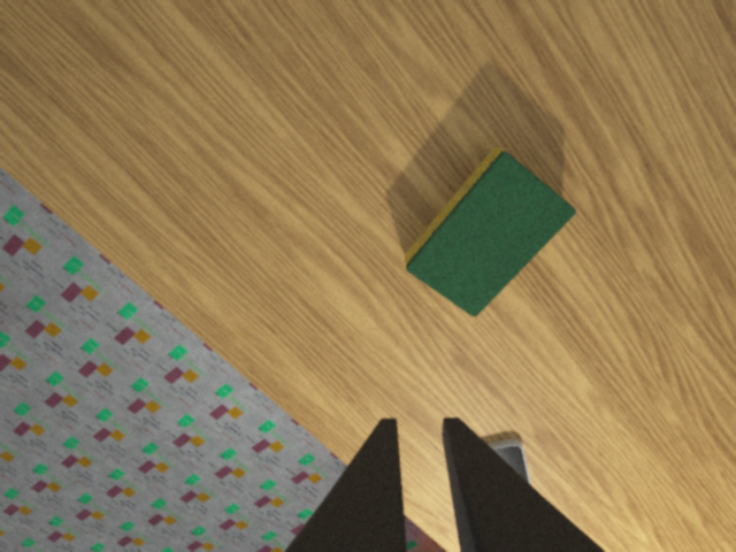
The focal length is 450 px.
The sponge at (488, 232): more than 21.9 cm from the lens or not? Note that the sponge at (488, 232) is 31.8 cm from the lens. yes
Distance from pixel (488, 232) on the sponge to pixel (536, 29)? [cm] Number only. 13.3
